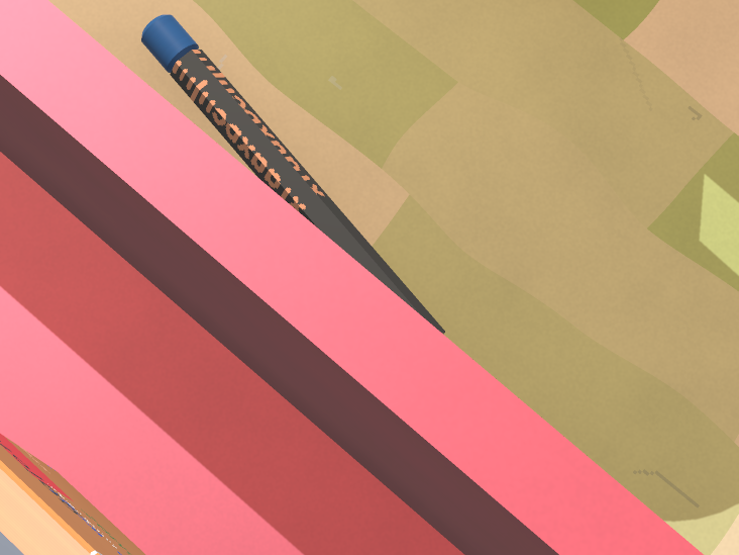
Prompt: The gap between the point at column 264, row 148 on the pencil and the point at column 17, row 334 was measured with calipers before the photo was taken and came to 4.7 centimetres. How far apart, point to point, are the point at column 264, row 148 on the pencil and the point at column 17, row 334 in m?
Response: 0.047 m

